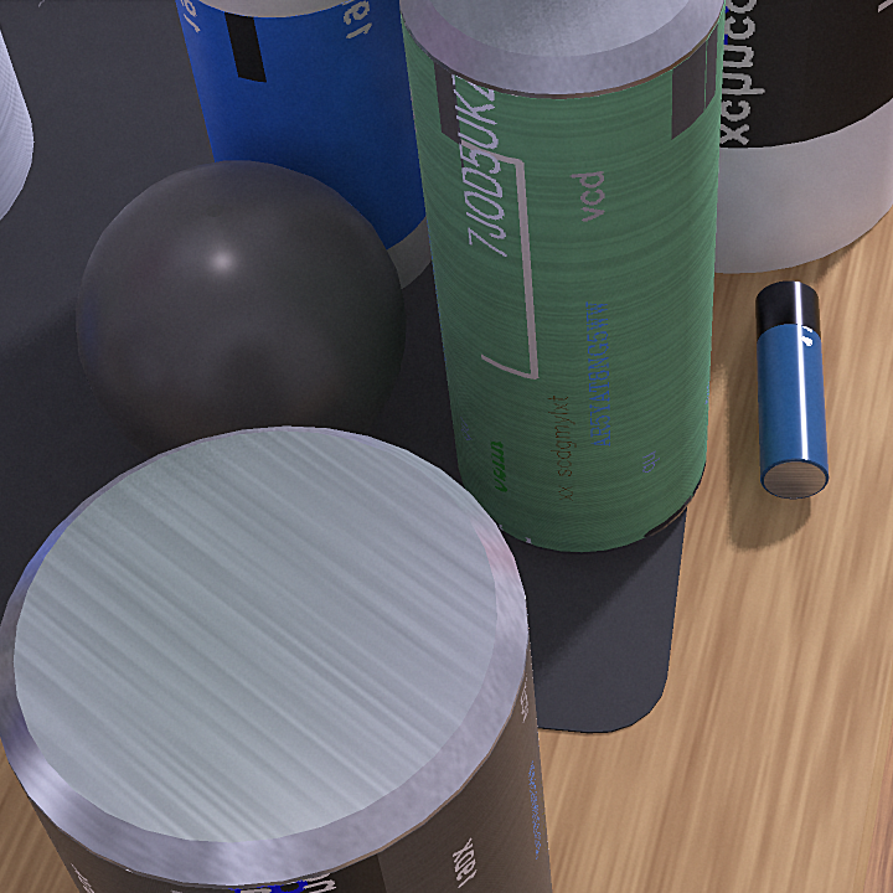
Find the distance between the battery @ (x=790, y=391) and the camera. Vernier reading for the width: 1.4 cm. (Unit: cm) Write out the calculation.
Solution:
True size = 1.4 cm (your figure)
Edges: (758, 391), (822, 388)
Apparent size = sqrt((822 - 758)^2 + (391 - 388)^2) = 64 px
Focal length: about 1940 px
Depth = focal length * true size / apparent size = 1940 * 1.4 / 64 = 42.4 cm
